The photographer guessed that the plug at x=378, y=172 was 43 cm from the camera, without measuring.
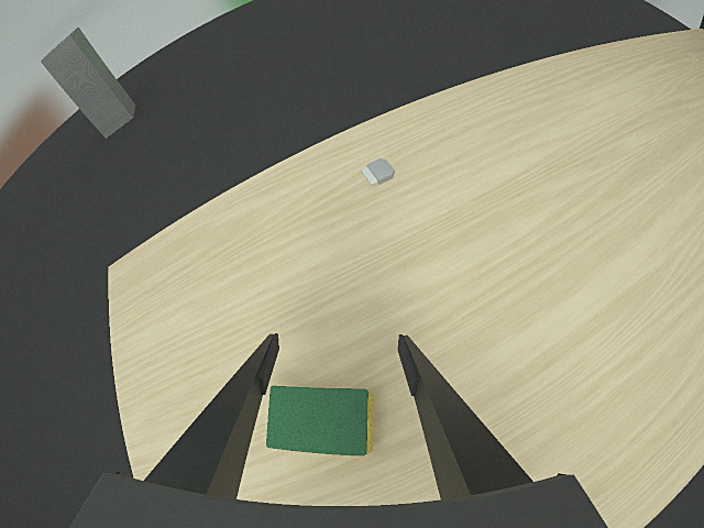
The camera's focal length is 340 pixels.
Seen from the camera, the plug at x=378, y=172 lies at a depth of 39.4 cm.
